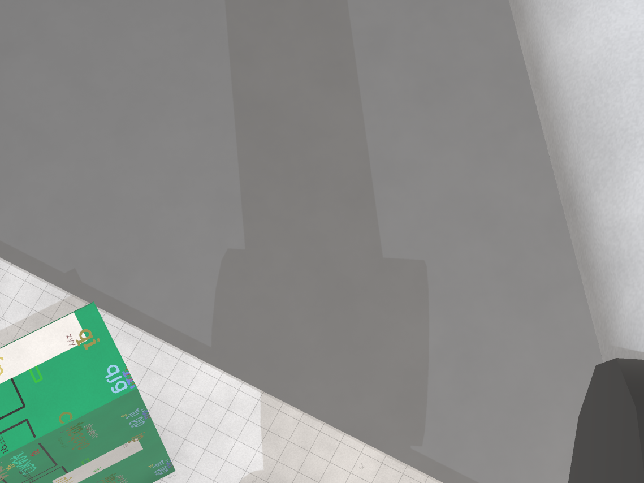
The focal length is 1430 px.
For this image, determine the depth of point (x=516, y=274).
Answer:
162 centimeters.
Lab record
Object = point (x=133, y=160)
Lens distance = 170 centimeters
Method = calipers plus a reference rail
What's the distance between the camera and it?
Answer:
170 centimeters.
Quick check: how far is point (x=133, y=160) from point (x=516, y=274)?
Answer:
47 centimeters.
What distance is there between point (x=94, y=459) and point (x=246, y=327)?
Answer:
81 centimeters.
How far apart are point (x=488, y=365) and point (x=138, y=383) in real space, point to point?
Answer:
73 centimeters.
